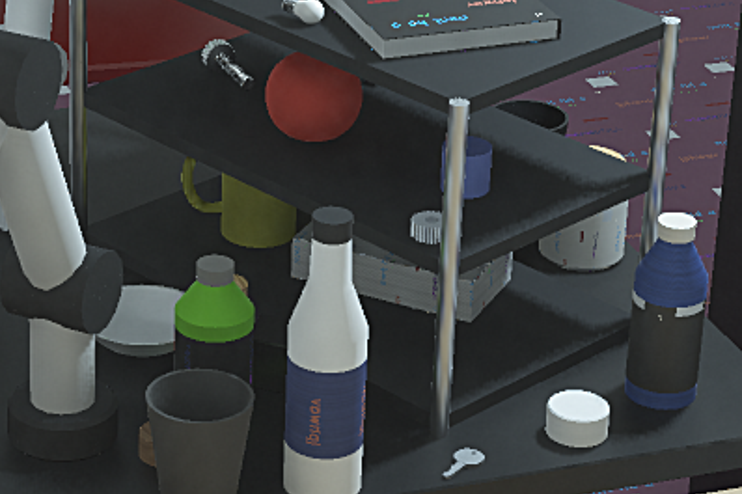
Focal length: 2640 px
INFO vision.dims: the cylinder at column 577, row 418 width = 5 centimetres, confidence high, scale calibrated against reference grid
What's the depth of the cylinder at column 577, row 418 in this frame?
217 centimetres.

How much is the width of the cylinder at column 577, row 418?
5 centimetres wide.

